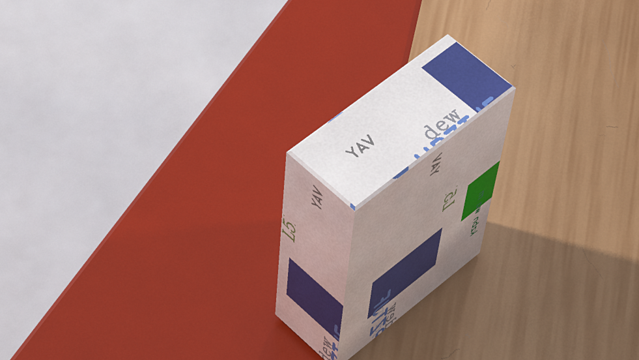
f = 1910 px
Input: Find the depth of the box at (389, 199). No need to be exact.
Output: The camera is 21 inches from the box at (389, 199).
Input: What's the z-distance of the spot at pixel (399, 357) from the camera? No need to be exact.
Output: Approximately 23 inches.
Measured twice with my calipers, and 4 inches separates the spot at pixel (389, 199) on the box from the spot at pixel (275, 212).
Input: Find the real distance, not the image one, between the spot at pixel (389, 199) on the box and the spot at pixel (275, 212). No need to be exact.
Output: 4 inches
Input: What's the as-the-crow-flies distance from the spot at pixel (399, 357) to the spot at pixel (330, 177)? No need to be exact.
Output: I get 4 inches.
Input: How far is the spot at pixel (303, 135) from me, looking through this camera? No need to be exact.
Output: It's 26 inches away.
